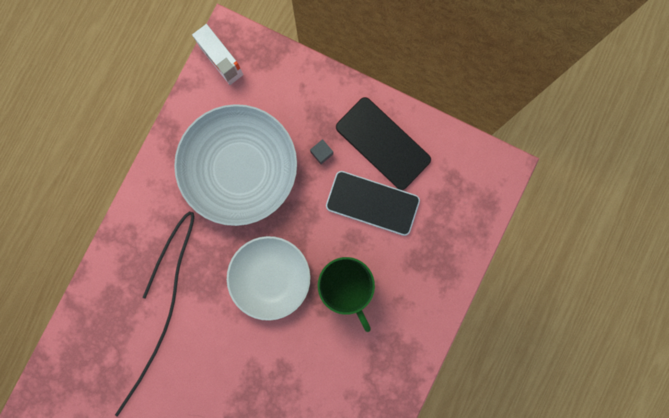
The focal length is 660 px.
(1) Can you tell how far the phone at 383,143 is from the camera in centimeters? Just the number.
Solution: 107.1
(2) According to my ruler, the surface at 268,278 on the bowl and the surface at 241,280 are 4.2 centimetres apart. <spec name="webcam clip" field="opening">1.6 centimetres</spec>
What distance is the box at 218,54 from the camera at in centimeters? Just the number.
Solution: 102.1
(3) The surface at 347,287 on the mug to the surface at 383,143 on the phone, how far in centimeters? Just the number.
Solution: 23.8
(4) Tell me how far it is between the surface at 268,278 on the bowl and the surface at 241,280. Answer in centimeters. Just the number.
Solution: 4.2
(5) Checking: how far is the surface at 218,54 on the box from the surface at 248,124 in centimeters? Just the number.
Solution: 11.6
